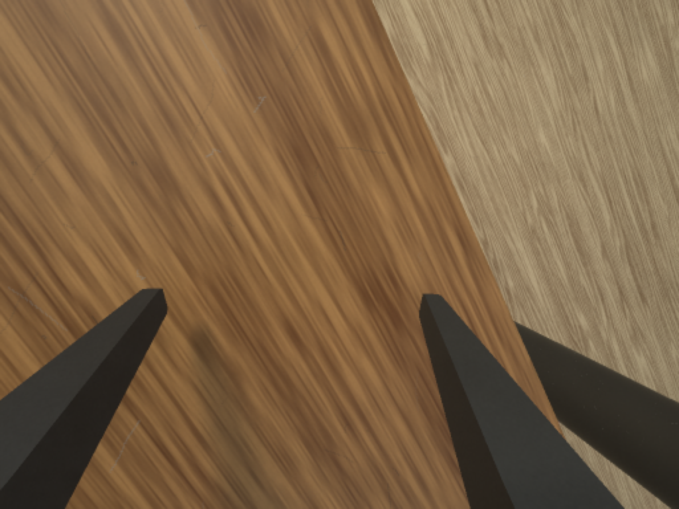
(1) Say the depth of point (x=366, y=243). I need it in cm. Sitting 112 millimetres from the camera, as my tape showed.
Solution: 11.2 centimetres.
